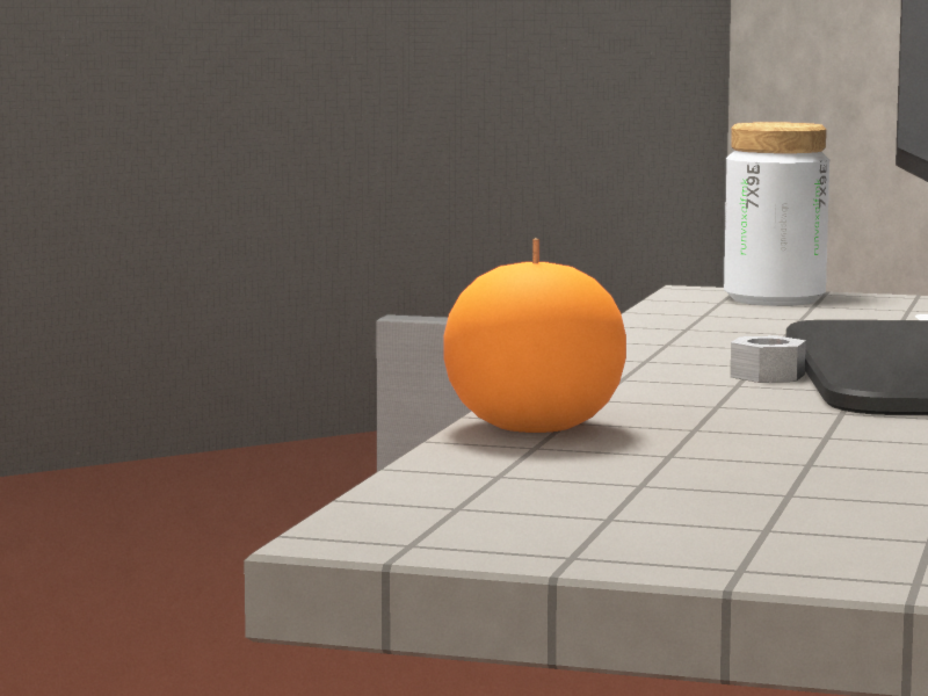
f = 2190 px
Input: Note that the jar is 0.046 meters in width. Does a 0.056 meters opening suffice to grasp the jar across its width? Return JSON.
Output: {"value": true}
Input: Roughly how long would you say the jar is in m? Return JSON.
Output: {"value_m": 0.083}
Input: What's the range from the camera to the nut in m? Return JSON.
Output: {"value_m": 0.805}
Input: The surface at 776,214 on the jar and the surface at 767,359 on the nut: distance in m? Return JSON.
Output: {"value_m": 0.203}
